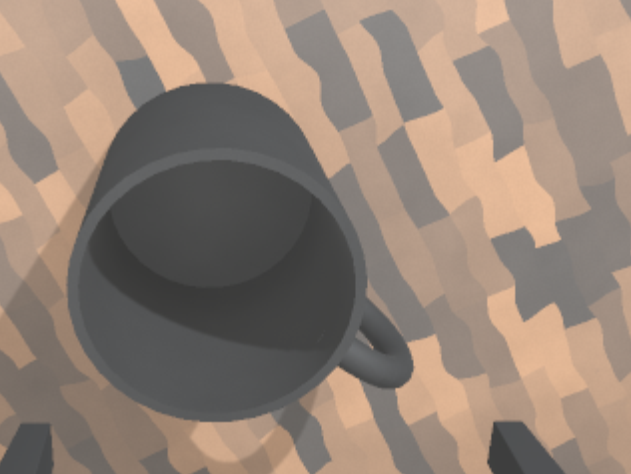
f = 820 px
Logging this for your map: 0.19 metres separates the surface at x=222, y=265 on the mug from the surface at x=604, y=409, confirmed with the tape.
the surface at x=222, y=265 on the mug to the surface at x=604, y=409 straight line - 0.19 metres.
